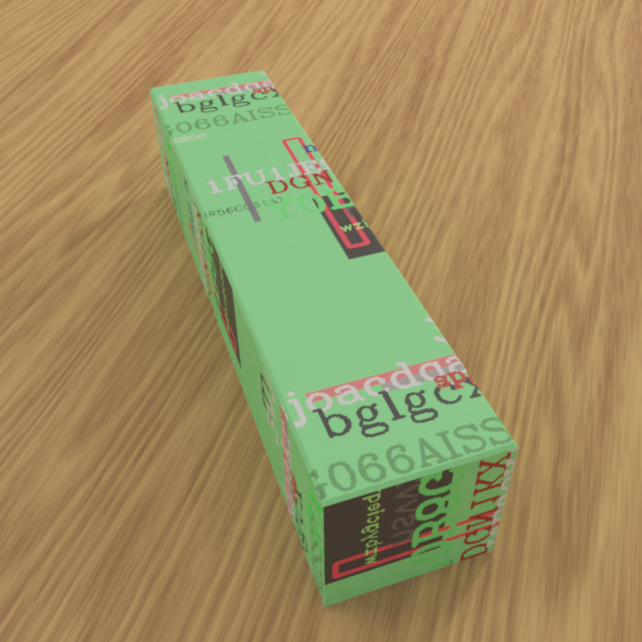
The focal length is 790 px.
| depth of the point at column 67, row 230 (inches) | 11 |
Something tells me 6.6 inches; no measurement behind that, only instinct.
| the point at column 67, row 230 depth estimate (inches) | 11 |
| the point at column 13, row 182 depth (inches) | 11.9 |
